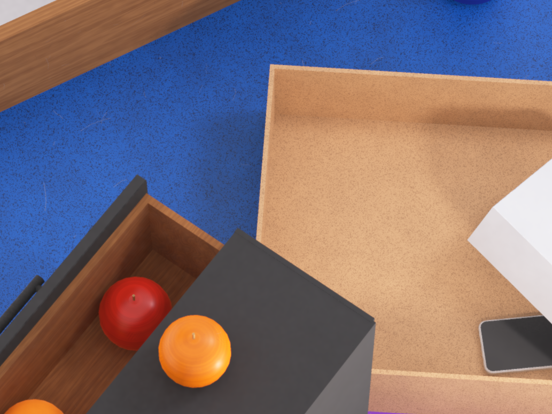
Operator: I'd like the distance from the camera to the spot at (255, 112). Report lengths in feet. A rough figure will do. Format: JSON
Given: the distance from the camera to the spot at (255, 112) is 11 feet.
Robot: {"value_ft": 11}
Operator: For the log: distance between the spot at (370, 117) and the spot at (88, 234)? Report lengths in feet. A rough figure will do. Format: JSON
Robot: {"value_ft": 3}
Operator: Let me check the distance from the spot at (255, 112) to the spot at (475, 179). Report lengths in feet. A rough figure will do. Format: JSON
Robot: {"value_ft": 1}
